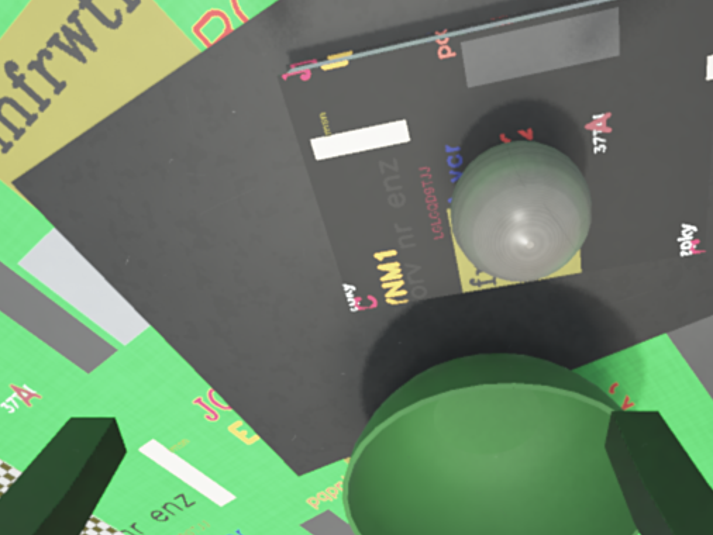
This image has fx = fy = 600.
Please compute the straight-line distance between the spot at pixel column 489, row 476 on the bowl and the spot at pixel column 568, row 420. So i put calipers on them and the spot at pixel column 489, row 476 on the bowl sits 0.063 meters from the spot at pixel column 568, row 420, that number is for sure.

0.063 meters

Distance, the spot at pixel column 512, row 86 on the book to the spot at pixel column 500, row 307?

0.116 meters

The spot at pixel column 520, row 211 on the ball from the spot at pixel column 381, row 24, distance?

0.098 meters

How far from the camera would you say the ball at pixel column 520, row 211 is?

0.199 meters

